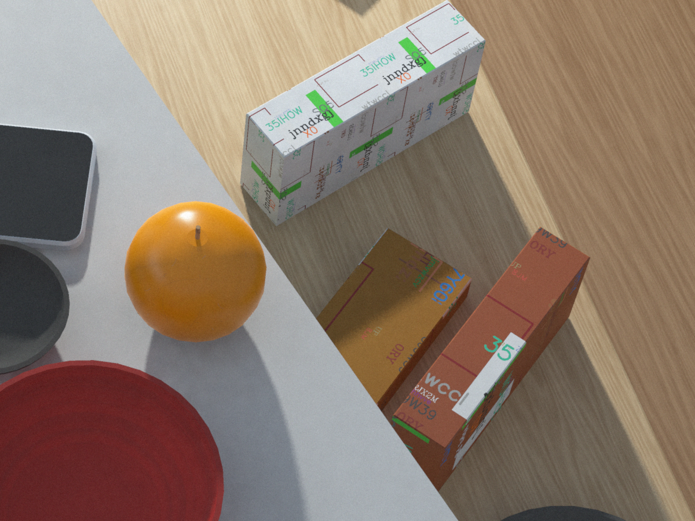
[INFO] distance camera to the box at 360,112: 1.434 metres
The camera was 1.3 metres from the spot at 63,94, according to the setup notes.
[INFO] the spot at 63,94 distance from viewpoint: 1.3 metres
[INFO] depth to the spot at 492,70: 2.586 metres
